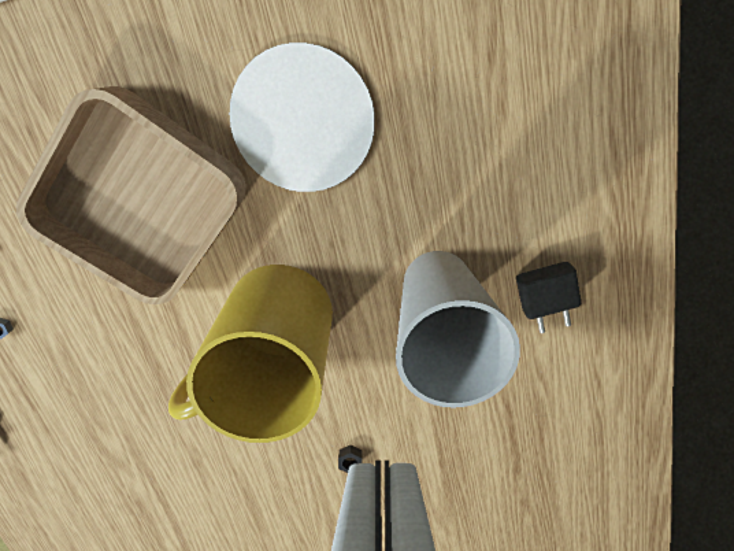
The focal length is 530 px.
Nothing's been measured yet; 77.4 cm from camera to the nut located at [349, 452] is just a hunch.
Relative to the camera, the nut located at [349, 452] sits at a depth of 42.5 cm.
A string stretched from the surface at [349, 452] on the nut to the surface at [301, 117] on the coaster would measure 26 cm.
